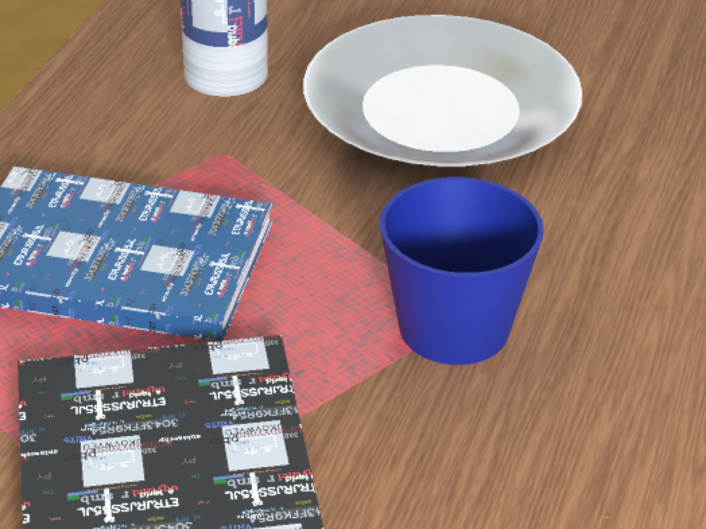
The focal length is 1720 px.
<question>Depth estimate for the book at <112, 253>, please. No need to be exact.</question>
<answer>104 cm, roughly.</answer>
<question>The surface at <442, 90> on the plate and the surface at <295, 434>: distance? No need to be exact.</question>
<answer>About 37 cm apart.</answer>
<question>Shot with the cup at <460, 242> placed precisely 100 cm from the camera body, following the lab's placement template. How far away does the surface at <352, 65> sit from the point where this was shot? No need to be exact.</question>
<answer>The camera is 119 cm from the surface at <352, 65>.</answer>
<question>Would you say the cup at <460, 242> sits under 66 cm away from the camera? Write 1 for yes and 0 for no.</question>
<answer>0</answer>
